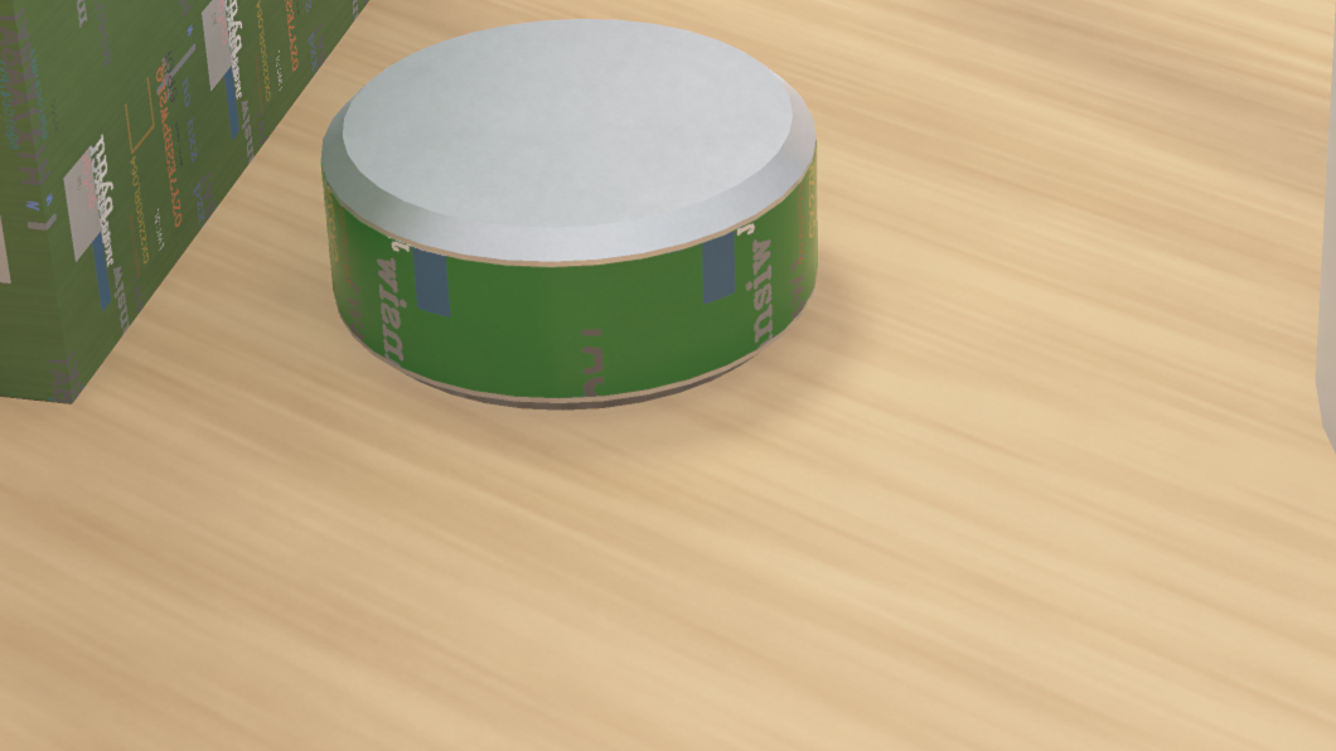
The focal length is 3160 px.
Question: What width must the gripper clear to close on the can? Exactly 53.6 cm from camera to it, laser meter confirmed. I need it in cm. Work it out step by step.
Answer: Distance ≈ 53.6 cm (from the question)
Edge pixels: (326, 227), (817, 201)
Size in the image = sqrt((817 - 326)^2 + (227 - 201)^2) = 492 px
Real size = distance * size in the image / focal length = 53.6 * 492 / 3160 = 8.3 cm
